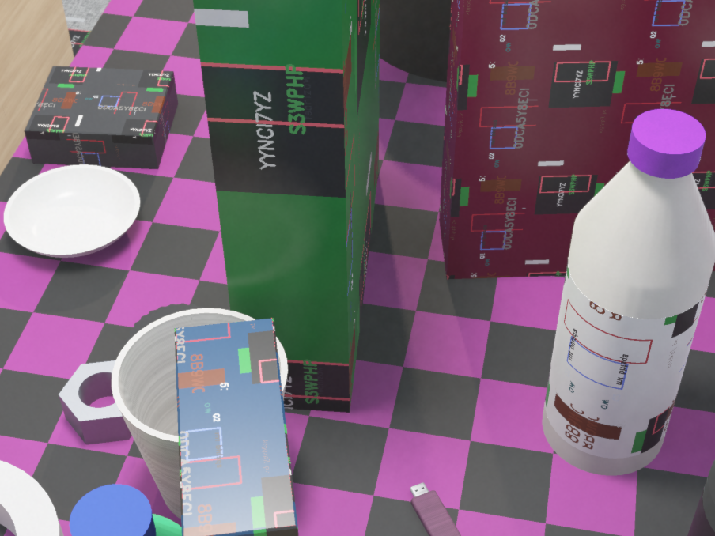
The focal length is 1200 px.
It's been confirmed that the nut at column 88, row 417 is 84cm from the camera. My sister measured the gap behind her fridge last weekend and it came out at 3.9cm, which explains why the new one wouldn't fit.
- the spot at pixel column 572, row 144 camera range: 87.6cm
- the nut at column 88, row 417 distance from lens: 84cm
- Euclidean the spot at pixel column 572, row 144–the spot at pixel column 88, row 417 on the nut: 39.7cm
